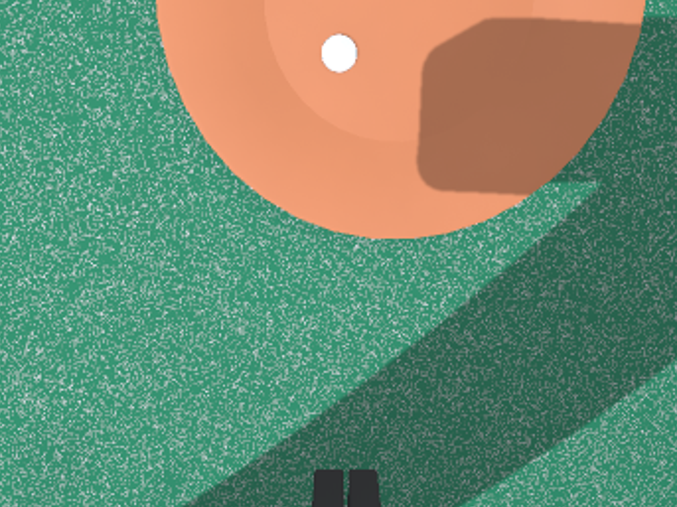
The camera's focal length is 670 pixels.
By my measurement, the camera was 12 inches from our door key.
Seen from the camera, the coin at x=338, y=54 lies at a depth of 13.8 inches.
